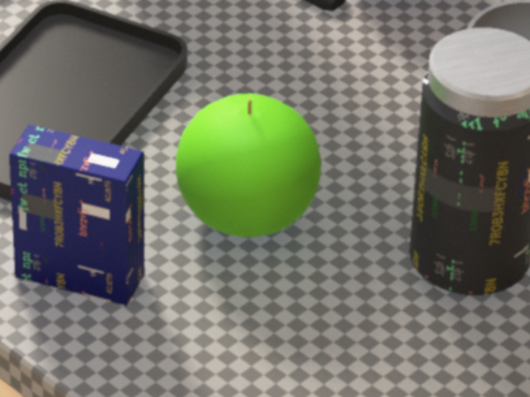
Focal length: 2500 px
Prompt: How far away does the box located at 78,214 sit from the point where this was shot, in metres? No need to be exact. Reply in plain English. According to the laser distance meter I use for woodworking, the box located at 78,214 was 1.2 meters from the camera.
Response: It's 1.2 meters.

